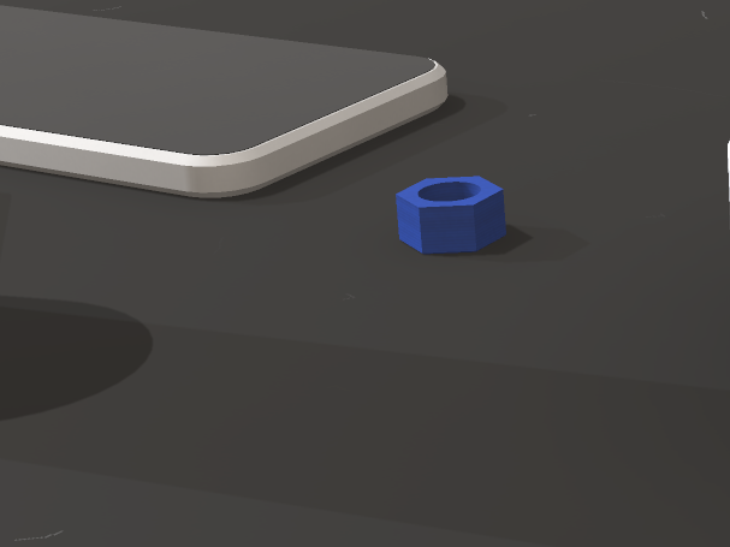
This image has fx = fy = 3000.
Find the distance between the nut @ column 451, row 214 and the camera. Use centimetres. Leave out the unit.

50.7

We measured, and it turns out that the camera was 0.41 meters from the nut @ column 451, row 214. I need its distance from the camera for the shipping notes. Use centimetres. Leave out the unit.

41

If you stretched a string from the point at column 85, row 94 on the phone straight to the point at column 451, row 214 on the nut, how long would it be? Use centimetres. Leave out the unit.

9.2

